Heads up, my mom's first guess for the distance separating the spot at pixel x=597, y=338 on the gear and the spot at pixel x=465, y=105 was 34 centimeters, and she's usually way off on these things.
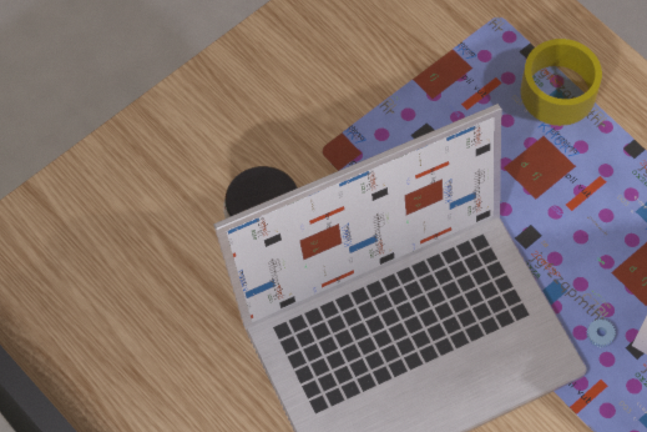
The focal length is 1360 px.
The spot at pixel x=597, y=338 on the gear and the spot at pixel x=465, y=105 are 33 centimeters apart.
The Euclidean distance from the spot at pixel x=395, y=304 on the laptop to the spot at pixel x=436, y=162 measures 18 centimeters.
